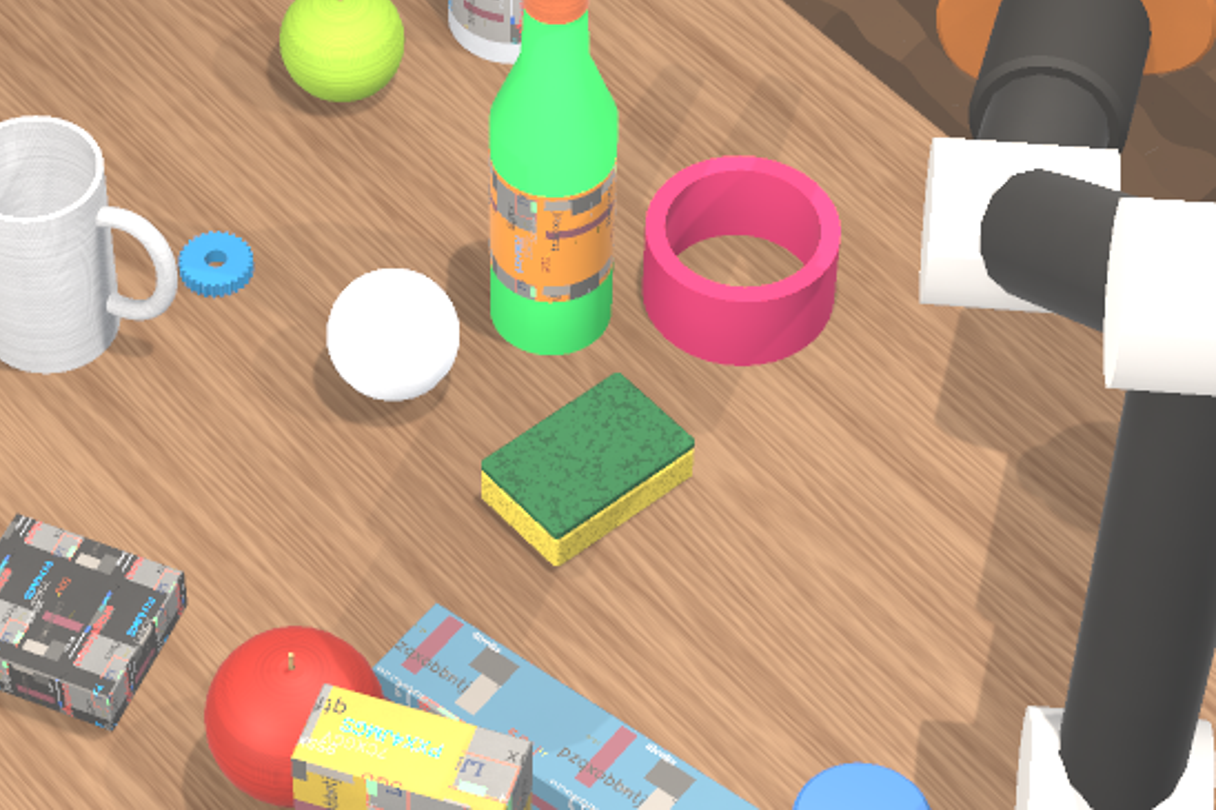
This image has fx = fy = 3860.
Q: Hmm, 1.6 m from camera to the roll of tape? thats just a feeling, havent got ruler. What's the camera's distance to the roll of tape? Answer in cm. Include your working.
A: True span ≈ 9.2 cm
Endpoints: (645, 252), (835, 269)
Span in the image = √((835 − 645)² + (269 − 252)²) = 191 px
Depth = focal length × true span / span in the image = 3860 × 9.2 / 191 = 185.9 cm
